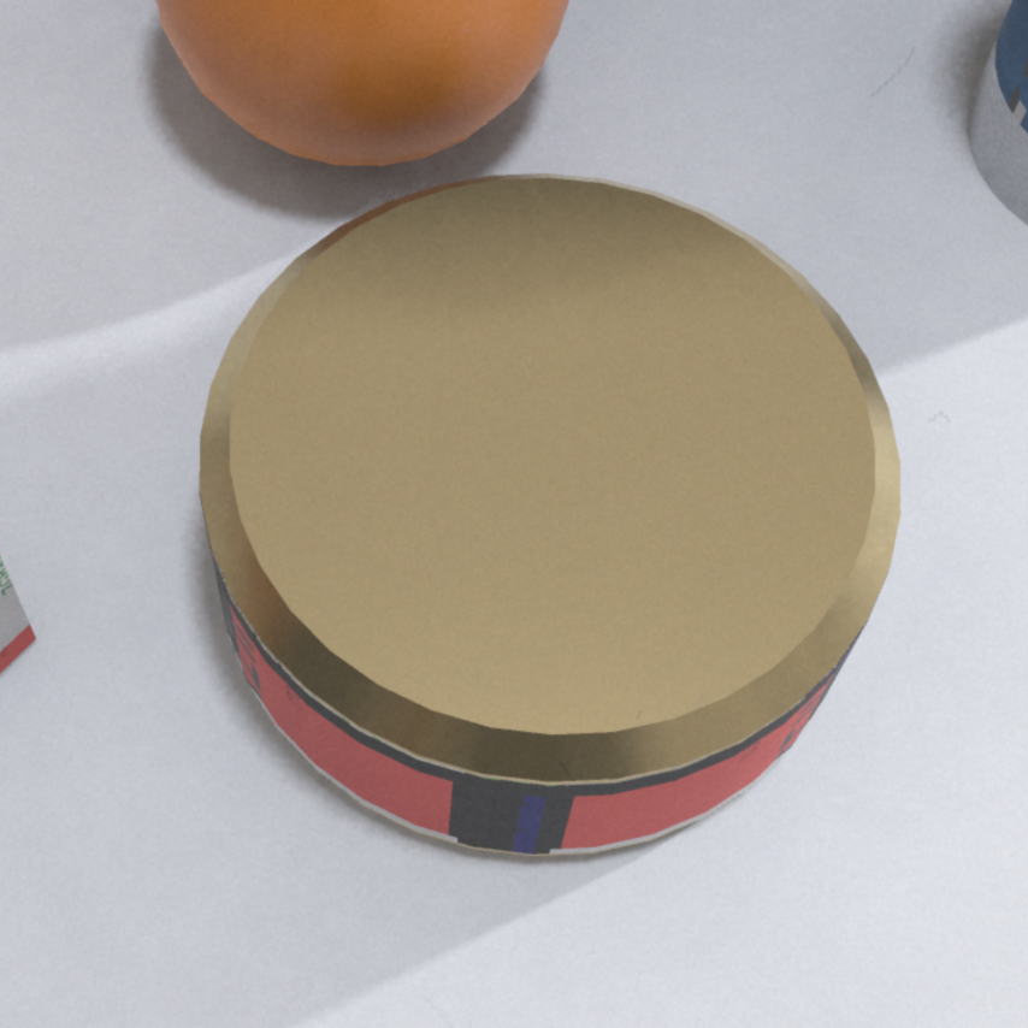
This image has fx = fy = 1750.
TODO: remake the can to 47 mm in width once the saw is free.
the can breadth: 83 mm.
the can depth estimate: 204 mm.
